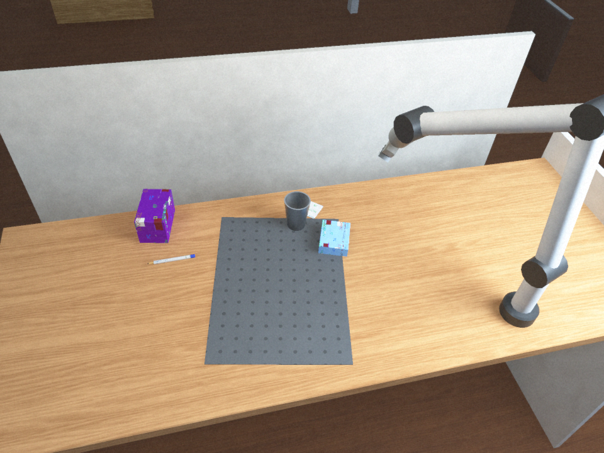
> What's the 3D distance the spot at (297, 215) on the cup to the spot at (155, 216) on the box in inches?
13.3 inches
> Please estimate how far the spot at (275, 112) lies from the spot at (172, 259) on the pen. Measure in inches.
22.5 inches
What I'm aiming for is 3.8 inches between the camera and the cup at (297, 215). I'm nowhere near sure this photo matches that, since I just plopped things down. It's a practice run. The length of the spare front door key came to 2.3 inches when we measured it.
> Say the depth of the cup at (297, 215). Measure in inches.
49.5 inches
